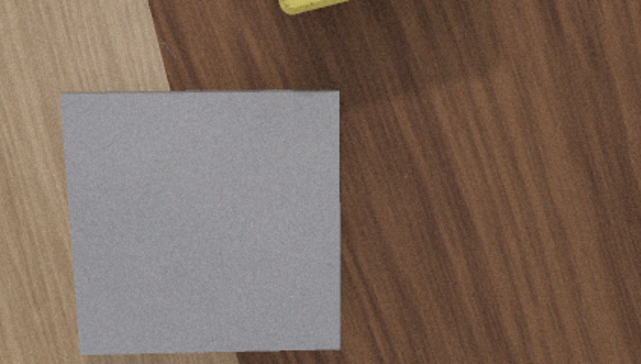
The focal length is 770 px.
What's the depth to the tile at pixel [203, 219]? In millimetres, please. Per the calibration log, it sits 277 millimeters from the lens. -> 277 millimeters.
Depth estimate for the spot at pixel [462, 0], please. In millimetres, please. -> 272 millimeters.
